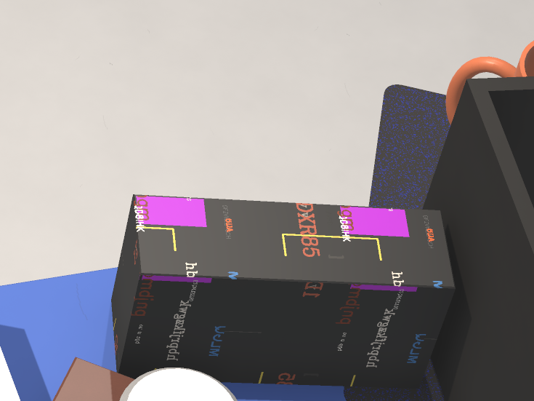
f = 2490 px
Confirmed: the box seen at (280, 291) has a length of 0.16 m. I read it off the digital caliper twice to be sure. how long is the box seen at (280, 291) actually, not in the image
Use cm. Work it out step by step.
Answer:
Real size ≈ 16.0 cm, as given
There's nothing to calculate: the length is 16.0 cm.
